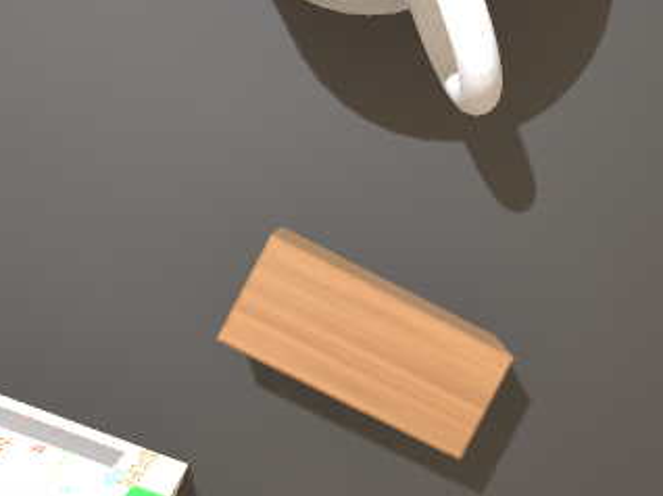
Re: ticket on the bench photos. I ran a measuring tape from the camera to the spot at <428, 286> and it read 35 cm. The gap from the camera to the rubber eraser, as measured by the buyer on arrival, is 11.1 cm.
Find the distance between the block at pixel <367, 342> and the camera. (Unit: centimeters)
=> About 30.5 cm.
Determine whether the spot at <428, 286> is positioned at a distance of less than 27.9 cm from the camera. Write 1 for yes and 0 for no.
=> 0
